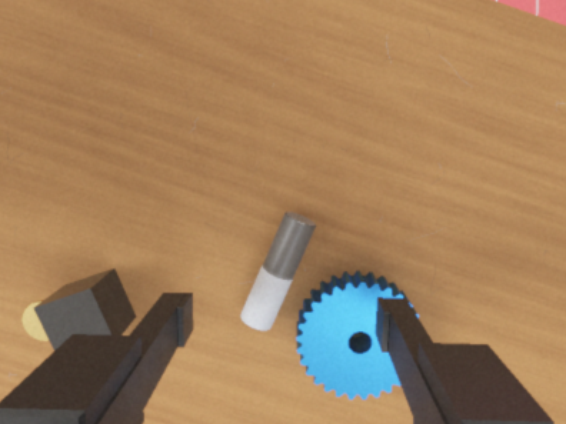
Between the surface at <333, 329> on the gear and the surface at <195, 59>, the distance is 12.5 cm.
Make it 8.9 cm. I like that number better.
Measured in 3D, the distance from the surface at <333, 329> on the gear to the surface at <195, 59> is 12.5 cm.
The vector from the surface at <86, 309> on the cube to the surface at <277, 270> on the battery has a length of 7.6 cm.
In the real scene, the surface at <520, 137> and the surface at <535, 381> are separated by 11.4 cm, point to point.
